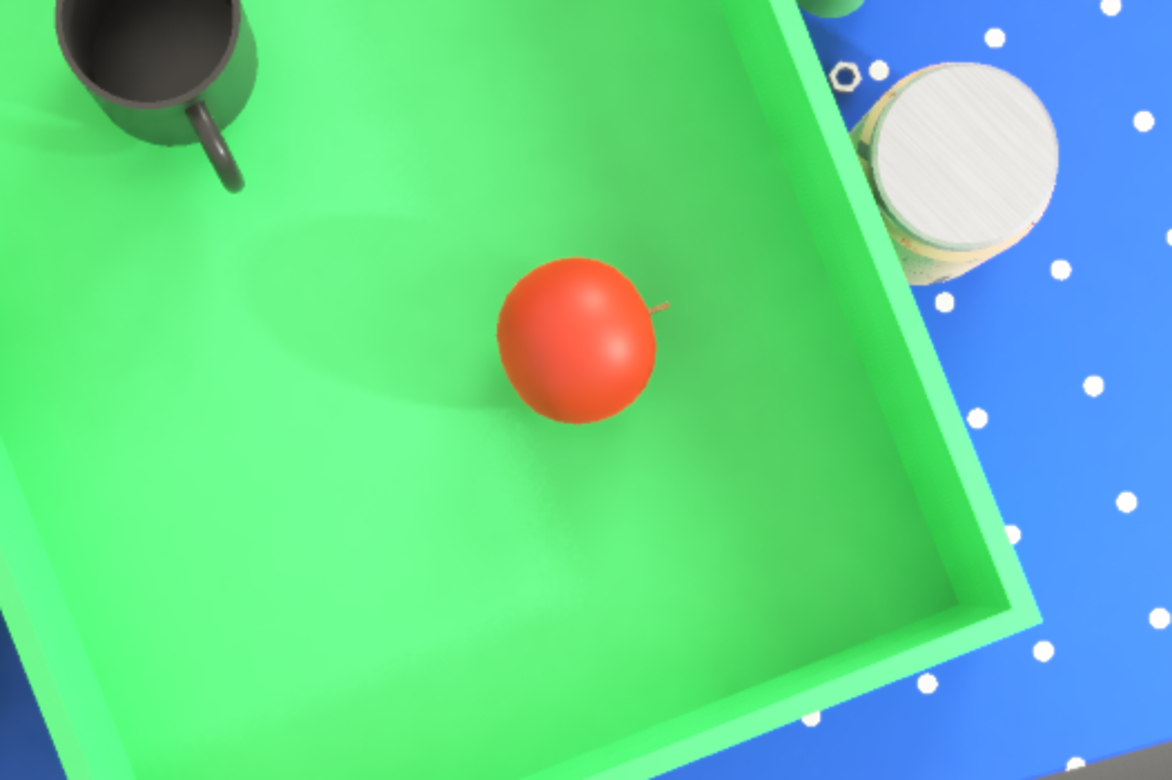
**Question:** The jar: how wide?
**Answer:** roughly 7.9 centimetres

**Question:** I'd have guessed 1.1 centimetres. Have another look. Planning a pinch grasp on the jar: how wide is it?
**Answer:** I'd put it at 7.9 centimetres.

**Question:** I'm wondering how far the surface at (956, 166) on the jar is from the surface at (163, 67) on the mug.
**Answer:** Somewhere around 36.6 centimetres.

